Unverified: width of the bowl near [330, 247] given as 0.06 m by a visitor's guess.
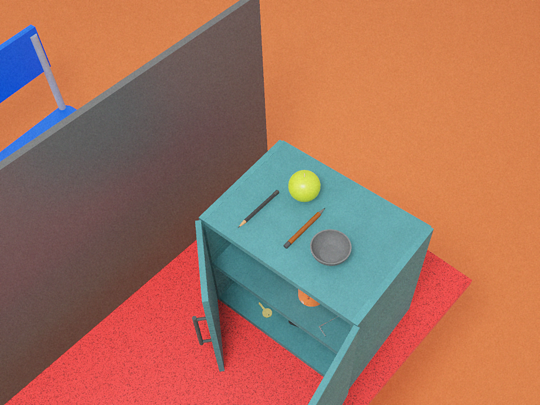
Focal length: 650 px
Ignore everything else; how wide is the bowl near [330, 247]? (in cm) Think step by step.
Depth ≈ 141.4 cm
Endpoints: (310, 247), (351, 247)
Span in the image = 351 - 310 = 41 px
True span = depth · span in the image / focal length = 141.4 · 41 / 650 = 8.9 cm
